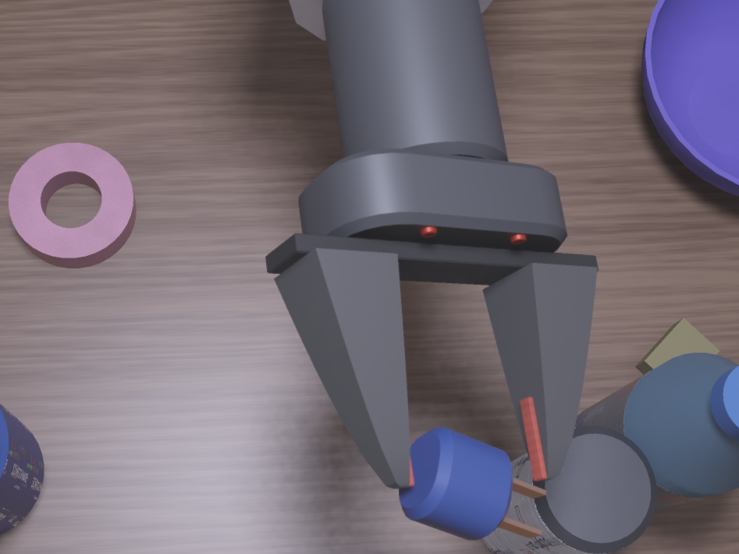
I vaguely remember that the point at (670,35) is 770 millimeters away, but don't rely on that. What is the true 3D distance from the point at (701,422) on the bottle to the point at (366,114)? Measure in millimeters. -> 205 millimeters
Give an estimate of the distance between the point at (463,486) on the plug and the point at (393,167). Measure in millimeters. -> 95 millimeters
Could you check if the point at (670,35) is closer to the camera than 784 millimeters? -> yes
